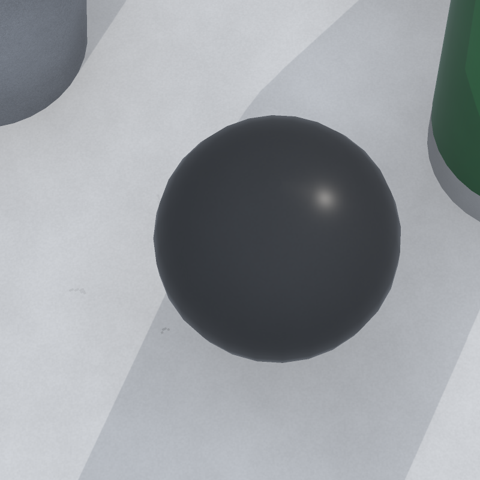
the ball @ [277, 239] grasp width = 6.4 cm.
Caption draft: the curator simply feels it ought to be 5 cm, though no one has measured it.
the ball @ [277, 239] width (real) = 6.4 cm.
